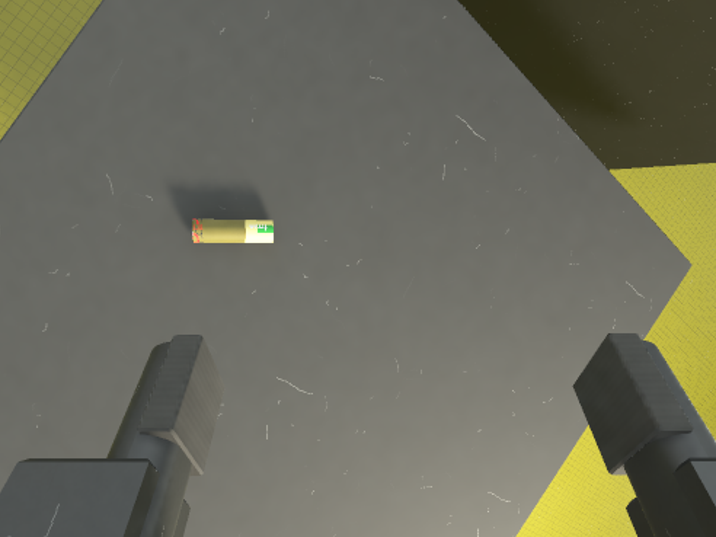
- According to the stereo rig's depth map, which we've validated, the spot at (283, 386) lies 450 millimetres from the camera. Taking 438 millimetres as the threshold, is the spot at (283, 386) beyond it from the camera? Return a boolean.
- true
